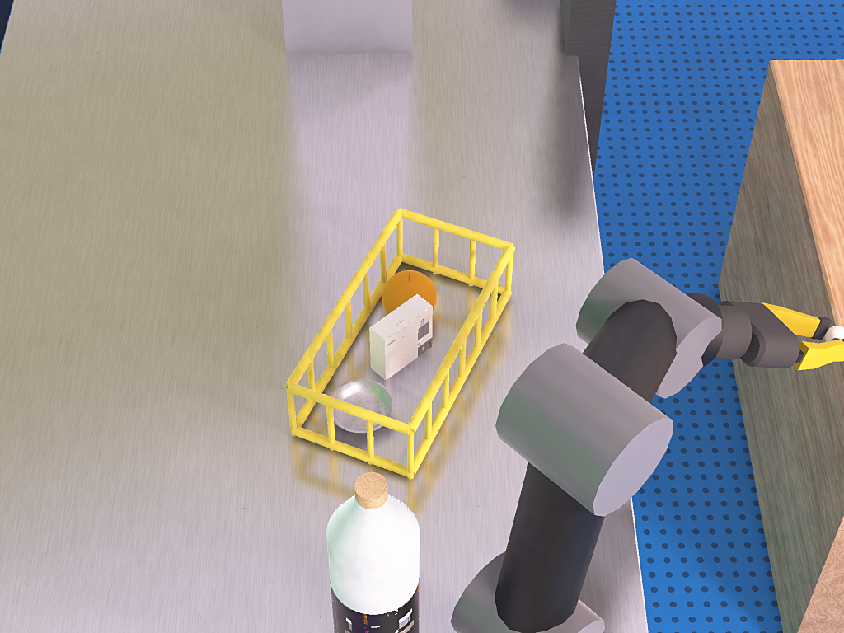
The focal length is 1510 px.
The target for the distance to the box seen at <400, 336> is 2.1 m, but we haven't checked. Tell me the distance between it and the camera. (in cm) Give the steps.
Physical size ≈ 9.2 cm
Endpoints: (370, 359), (432, 314)
Size in the image = √((432 − 370)² + (359 − 314)²) = 77 px
Distance from the camera = focal length × physical size / size in the image = 1510 × 9.2 / 77 = 180.4 cm
